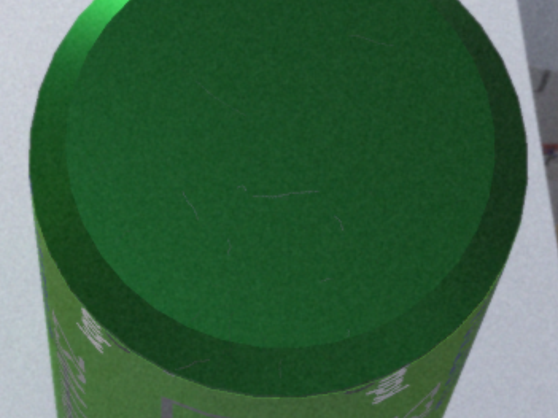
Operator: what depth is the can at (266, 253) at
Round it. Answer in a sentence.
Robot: The depth of the can at (266, 253) is 12 inches.
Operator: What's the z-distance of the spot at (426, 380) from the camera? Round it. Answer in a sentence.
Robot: The camera sees the spot at (426, 380) at a depth of 12 inches.
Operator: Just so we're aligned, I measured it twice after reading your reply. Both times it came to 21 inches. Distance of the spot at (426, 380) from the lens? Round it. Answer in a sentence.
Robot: In camera coordinates, the spot at (426, 380) has a depth of 21 inches.
